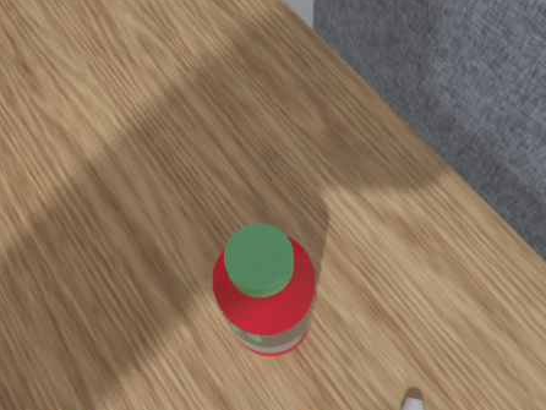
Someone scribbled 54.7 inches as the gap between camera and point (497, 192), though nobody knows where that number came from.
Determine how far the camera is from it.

40.5 inches

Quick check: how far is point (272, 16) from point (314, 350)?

10.3 inches

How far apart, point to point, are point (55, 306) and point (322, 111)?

9 inches

